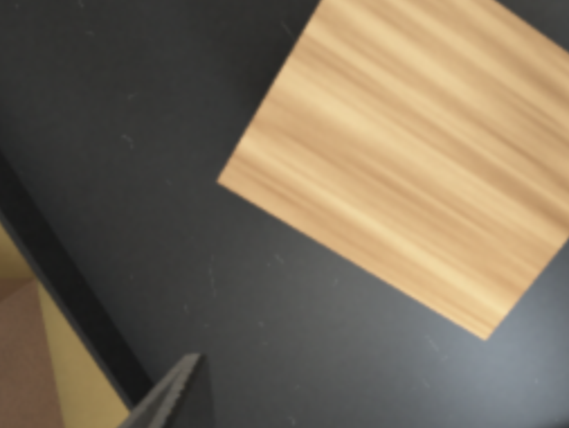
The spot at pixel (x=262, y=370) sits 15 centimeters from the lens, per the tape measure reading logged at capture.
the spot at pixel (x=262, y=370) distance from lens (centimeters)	15
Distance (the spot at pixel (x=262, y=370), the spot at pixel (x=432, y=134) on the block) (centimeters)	9.7
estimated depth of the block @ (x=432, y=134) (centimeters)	7.9
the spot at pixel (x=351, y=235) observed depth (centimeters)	8.8
